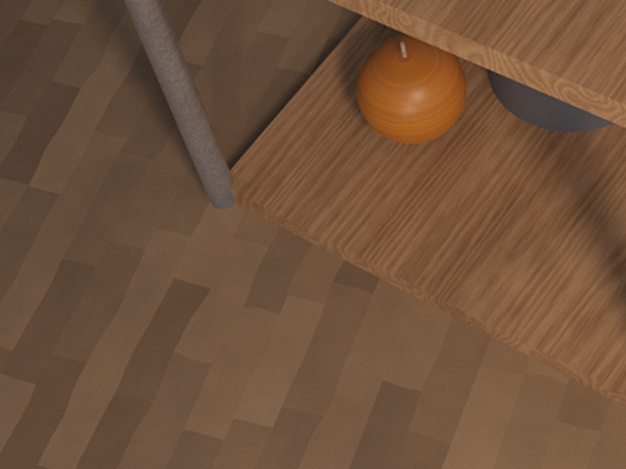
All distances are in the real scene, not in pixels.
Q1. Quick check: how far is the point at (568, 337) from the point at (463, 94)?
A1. It comes to 15.4 cm.

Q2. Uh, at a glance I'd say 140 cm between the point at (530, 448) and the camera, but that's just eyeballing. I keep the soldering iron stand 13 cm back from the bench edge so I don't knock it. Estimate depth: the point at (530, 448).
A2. Looks like 73.5 cm.

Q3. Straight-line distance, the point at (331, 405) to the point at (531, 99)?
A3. About 20.6 cm apart.

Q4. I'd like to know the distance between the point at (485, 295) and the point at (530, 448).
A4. Straight line: 8.8 cm.

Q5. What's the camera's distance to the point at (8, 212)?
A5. Around 88.7 cm.

